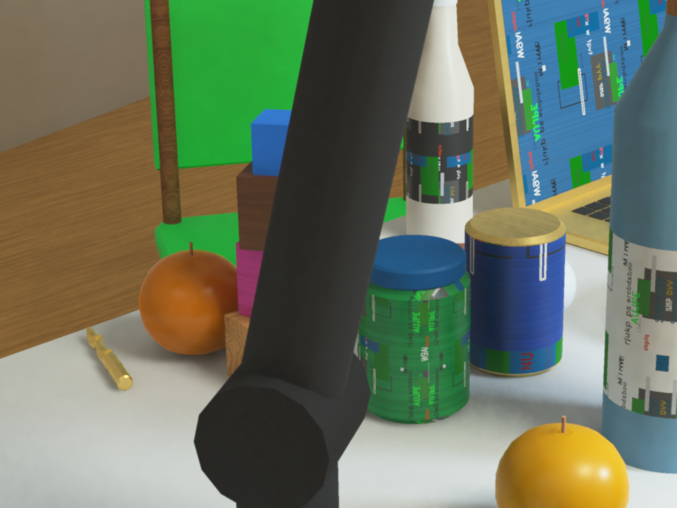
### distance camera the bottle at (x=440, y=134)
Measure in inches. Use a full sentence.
The distance from the camera to the bottle at (x=440, y=134) is 57 in.

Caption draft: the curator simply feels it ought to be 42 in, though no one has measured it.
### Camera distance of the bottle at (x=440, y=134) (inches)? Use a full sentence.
The camera sees the bottle at (x=440, y=134) at a depth of 57 in.

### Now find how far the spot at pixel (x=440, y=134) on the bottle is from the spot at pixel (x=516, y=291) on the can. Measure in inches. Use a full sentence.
Measured in 3D, the distance from the spot at pixel (x=516, y=291) on the can to the spot at pixel (x=440, y=134) on the bottle is 11 in.

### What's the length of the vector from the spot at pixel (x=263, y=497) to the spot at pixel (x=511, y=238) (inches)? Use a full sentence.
The Euclidean distance from the spot at pixel (x=263, y=497) to the spot at pixel (x=511, y=238) measures 14 in.

